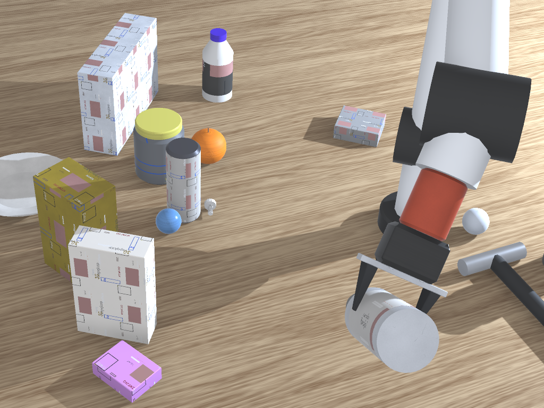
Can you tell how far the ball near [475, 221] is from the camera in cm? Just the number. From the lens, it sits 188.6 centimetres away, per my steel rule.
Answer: 188.6
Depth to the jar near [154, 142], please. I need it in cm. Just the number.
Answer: 192
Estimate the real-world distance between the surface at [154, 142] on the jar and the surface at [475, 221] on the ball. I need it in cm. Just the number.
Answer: 69.8
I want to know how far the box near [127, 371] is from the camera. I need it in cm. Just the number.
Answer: 154
